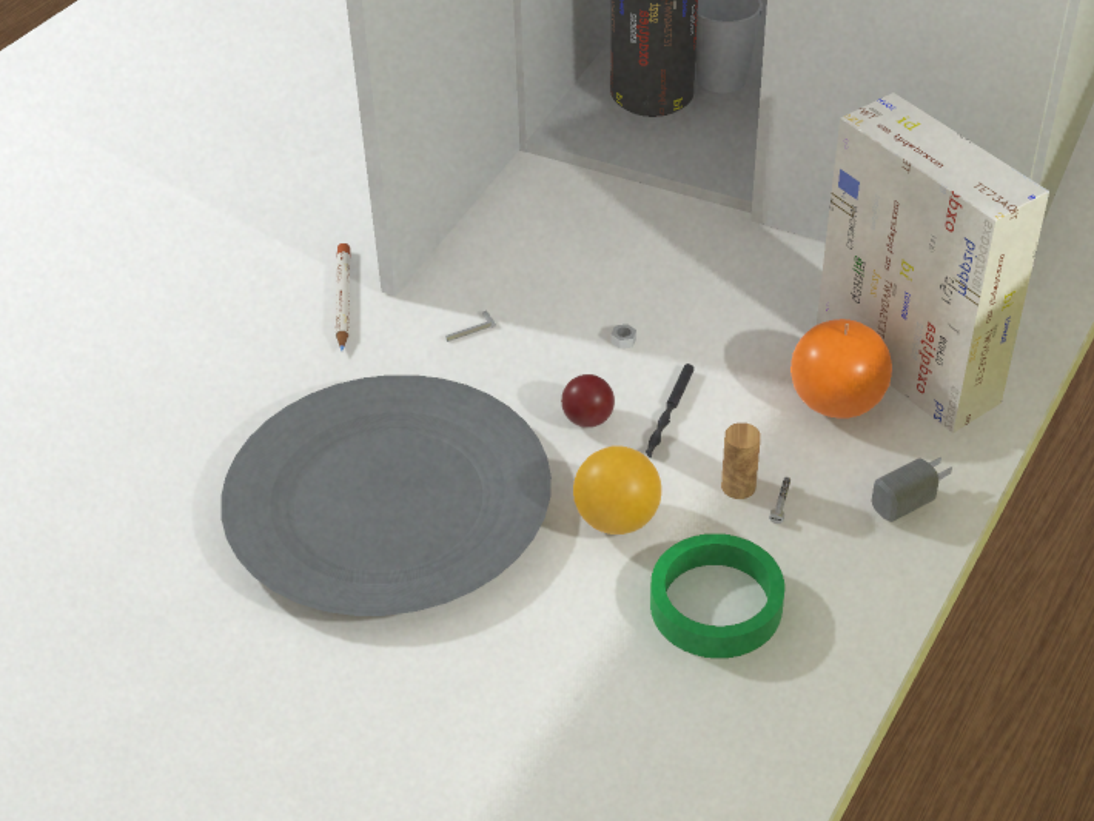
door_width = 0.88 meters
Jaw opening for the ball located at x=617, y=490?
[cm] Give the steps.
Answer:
Distance ≈ 123.7 cm
Opposite edges: (586, 521), (648, 459)
Size in the image = √((648 − 586)² + (521 − 459)²) = 88 px
Focal length ≈ 1680 px
Physical size = distance × size in the image / focal length = 123.7 × 88 / 1680 = 6.5 cm
